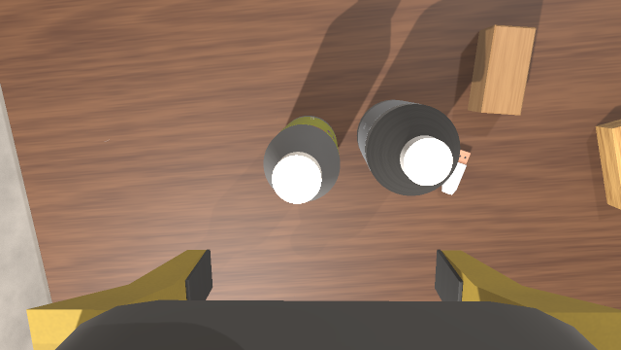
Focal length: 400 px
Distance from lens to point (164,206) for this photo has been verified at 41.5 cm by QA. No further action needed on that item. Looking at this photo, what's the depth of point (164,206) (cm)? 41.5 cm
